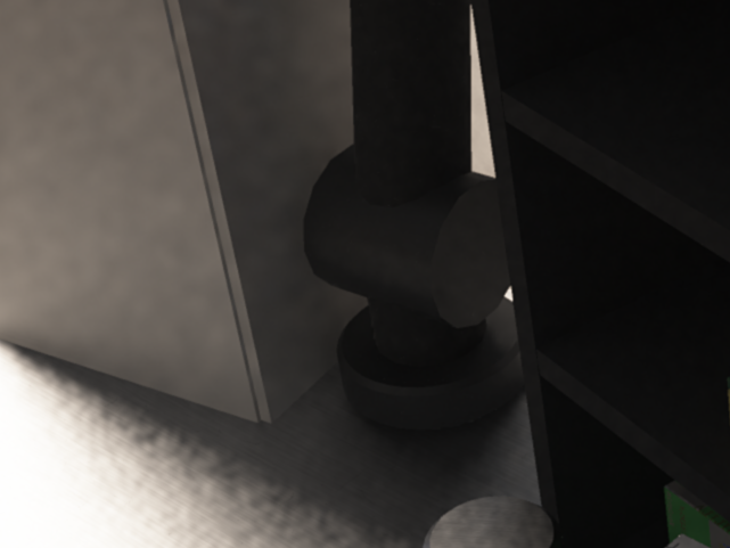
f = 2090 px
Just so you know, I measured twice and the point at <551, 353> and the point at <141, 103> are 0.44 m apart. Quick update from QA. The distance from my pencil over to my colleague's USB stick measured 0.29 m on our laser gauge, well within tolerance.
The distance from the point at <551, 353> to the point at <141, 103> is 0.44 m.
